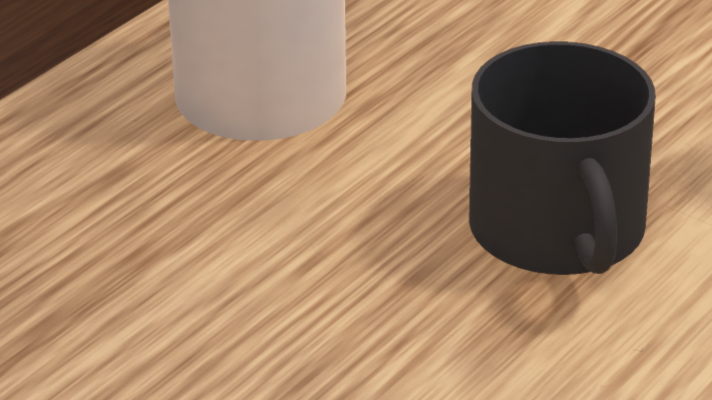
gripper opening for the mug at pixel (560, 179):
3.3 inches
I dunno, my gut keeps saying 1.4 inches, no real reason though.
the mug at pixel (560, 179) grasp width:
3.3 inches
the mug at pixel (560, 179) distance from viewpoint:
39 inches
